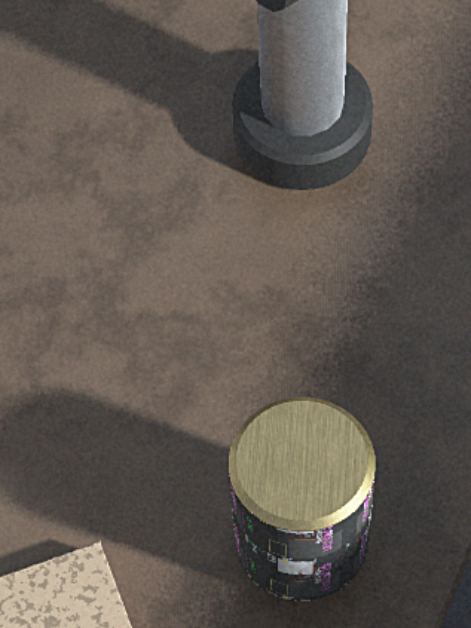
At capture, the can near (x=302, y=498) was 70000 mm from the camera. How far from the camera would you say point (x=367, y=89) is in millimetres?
1111 mm.
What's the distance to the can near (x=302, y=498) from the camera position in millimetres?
Roughly 900 mm. The 70000 mm figure must have the wrong number or unit.
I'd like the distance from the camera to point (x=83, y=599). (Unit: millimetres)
968 mm.
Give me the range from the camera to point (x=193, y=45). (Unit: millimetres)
1171 mm.
